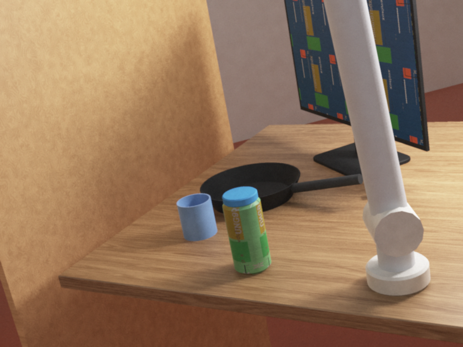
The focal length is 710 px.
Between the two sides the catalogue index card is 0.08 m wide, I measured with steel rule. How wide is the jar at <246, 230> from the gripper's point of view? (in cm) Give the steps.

Depth ≈ 131.2 cm
Opposite edges: (227, 234), (265, 227)
Span in pixels = √((265 − 227)² + (234 − 227)²) = 39 px
Real span = depth × span in pixels / focal length = 131.2 × 39 / 710 = 7.2 cm
